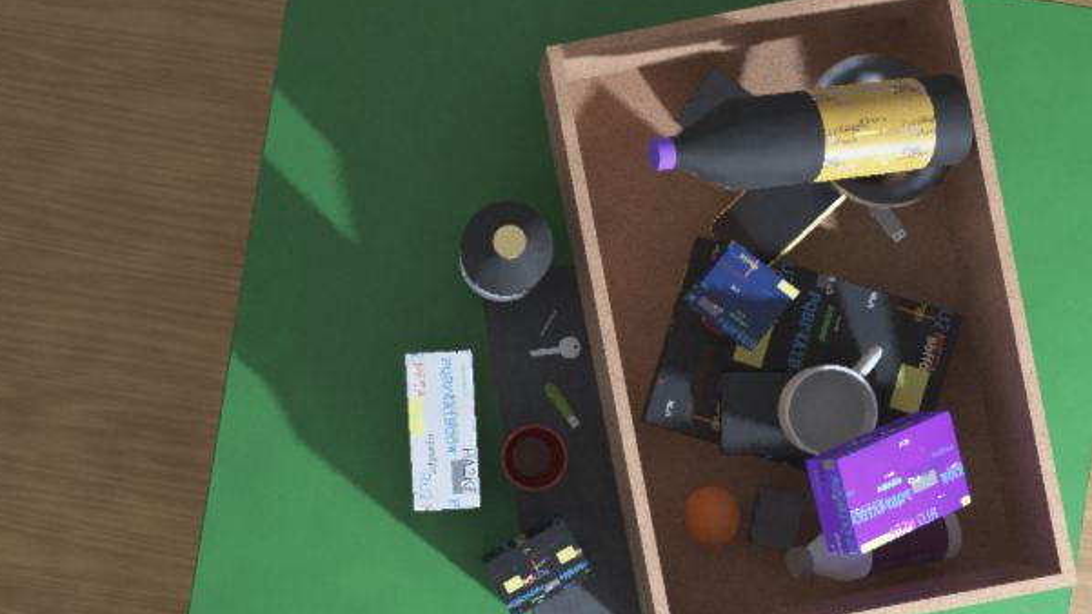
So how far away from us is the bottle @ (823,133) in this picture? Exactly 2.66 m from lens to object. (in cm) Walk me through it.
Distance ≈ 266.0 cm, as given
Answer: 266.0 cm
